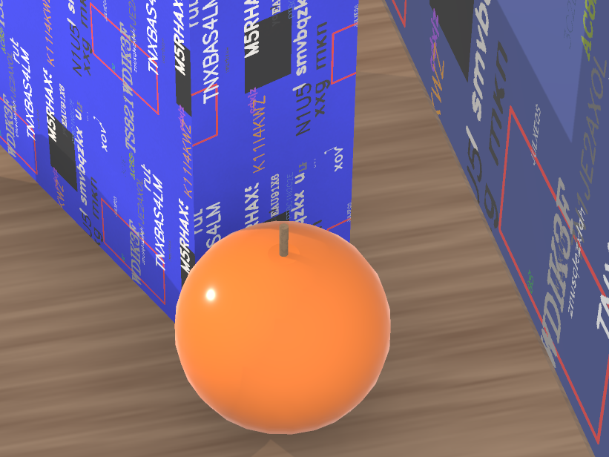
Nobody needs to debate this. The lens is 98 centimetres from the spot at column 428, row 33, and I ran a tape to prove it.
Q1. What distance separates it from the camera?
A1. 98 centimetres

